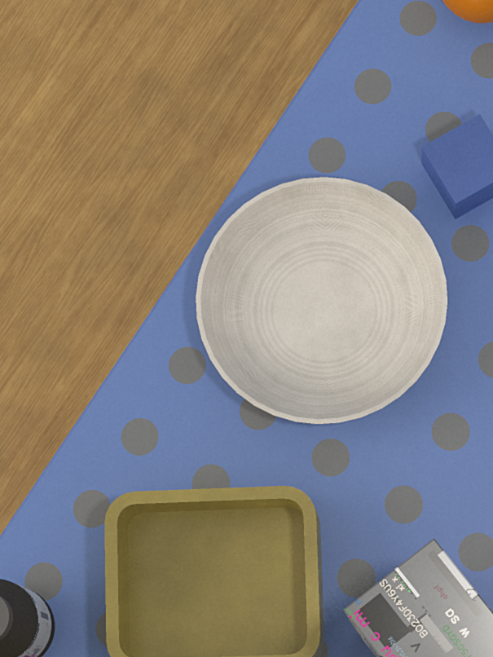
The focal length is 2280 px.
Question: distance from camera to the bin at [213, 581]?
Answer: 1.44 metres

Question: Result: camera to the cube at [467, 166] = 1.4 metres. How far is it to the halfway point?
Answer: 0.7 metres

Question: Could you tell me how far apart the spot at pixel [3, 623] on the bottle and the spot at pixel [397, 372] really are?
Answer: 0.29 metres

